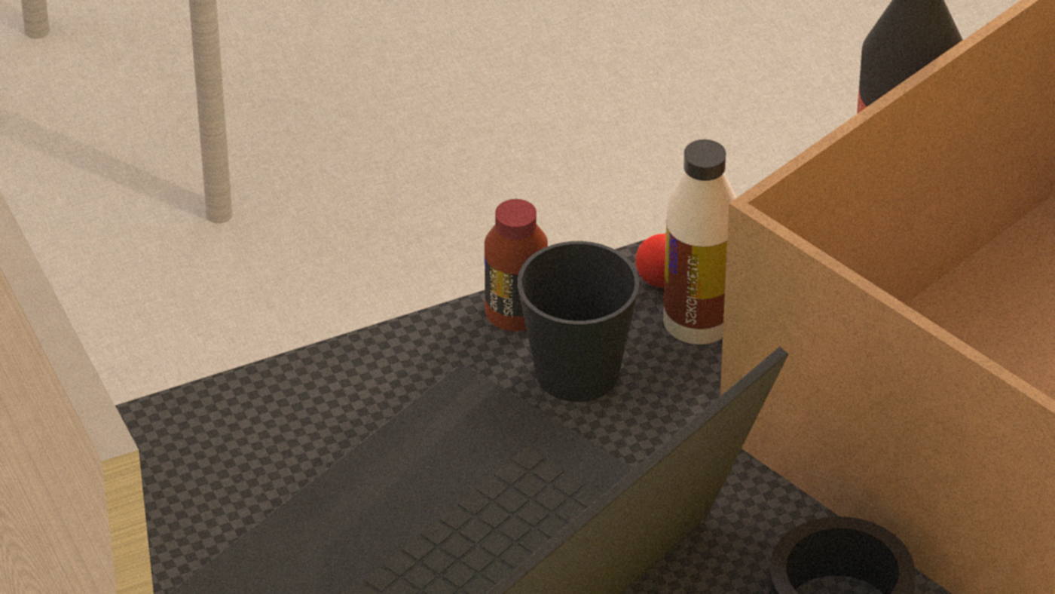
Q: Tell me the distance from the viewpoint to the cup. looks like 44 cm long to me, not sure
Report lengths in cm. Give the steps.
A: Real size: about 11.4 cm
Opposite edges: (578, 241), (578, 401)
Apparent size = 401 - 241 = 160 px
Focal length: about 3830 px
Distance from the camera = focal length * real size / apparent size = 3830 * 11.4 / 160 = 272.9 cm
